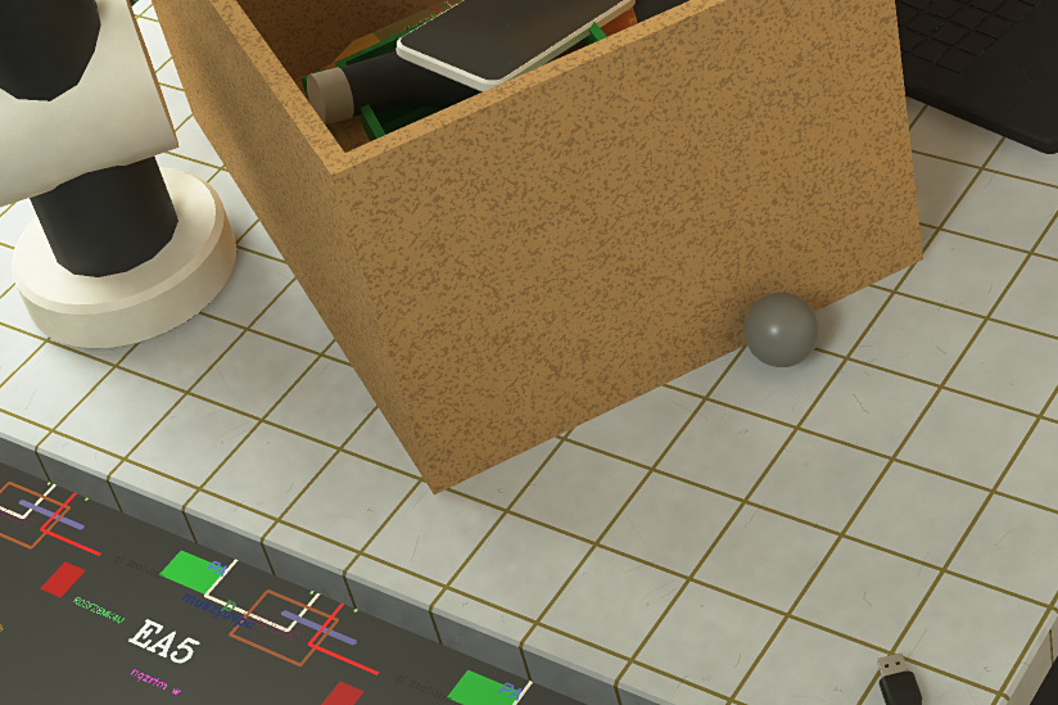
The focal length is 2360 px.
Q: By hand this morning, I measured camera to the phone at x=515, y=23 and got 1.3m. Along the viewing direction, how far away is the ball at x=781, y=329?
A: It's 1.208m away.
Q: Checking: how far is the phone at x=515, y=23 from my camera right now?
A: I'll go with the given 1.3m.
